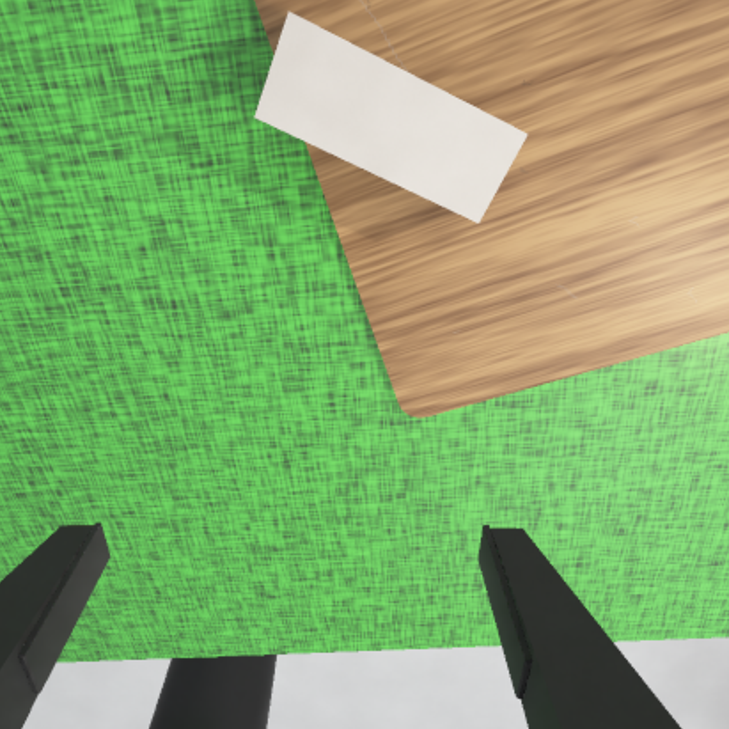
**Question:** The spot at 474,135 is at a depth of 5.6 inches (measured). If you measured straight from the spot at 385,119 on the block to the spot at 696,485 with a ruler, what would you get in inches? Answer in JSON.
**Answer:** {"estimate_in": 7.3}

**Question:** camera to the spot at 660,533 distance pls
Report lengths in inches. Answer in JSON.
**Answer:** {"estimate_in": 9.1}

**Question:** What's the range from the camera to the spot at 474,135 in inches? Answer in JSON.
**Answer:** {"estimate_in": 5.6}

